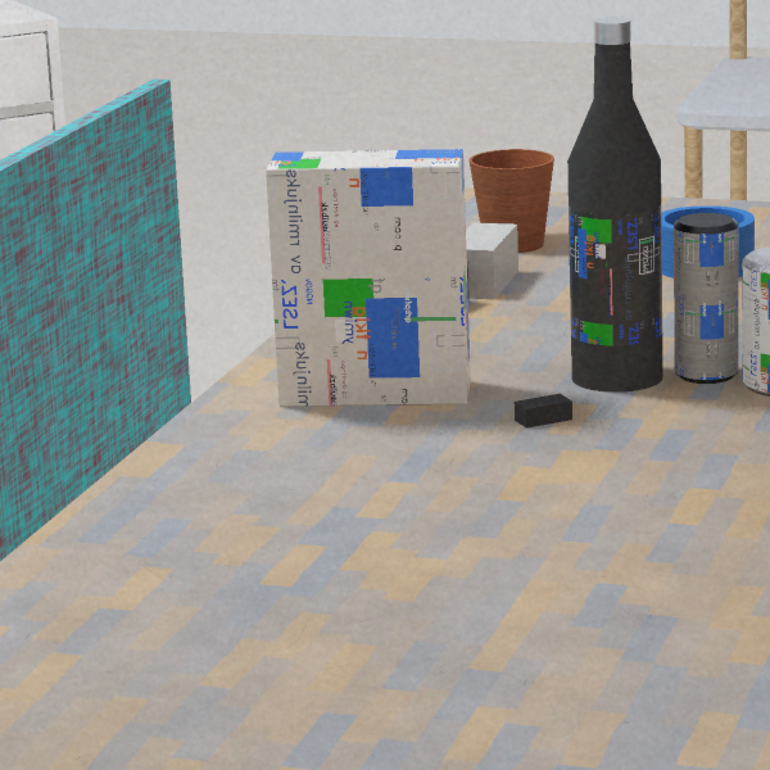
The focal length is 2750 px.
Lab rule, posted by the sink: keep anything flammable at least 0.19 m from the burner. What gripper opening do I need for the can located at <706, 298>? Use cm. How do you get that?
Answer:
Depth ≈ 225.7 cm
Endpoints: (674, 298), (737, 298)
Span in the image = 737 − 674 = 63 px
Real span = depth × span in the image / focal length = 225.7 × 63 / 2750 = 5.2 cm
